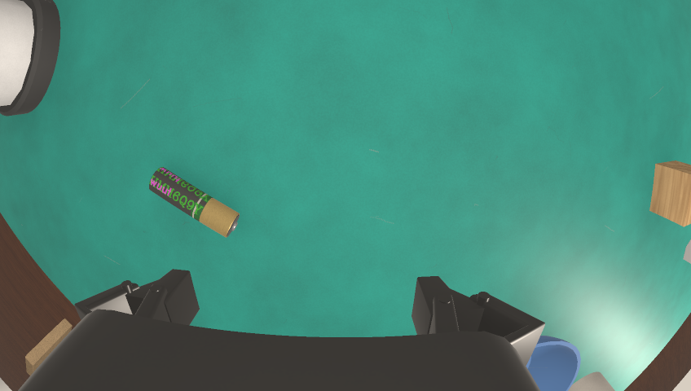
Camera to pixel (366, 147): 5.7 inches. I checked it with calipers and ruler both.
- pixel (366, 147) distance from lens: 5.7 inches
